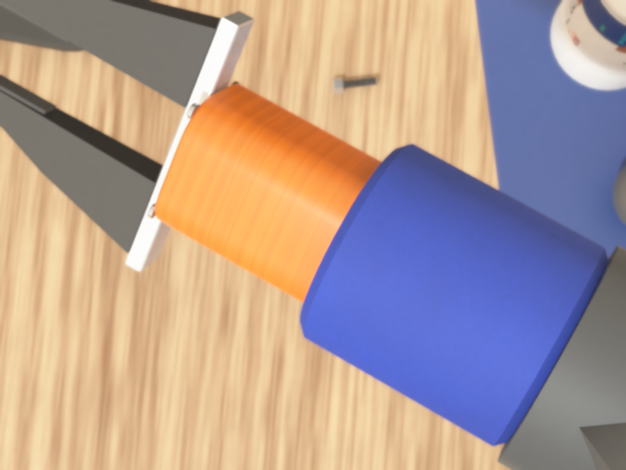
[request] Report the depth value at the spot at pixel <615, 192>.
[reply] Approx. 0.688 m.
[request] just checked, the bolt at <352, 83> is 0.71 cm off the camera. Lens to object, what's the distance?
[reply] I think there's been a mix-up: it looks like 0.714 m, not 0.71 cm.
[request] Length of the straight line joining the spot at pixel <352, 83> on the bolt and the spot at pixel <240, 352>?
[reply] Approx. 0.154 m.
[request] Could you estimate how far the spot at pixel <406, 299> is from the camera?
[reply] Approx. 0.356 m.
